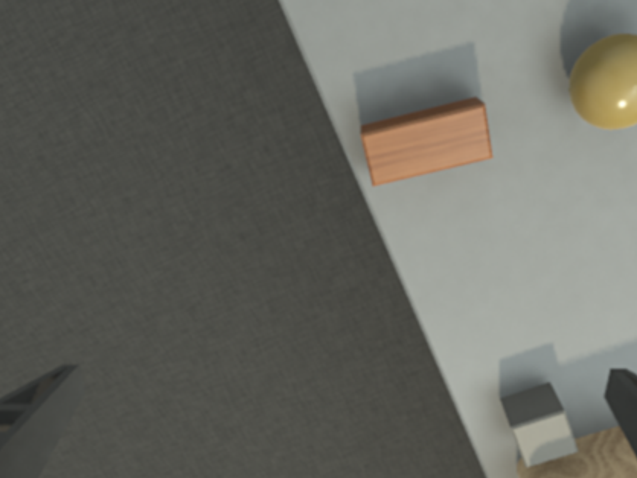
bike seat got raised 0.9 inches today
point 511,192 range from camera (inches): 13.3
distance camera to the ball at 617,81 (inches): 10.9
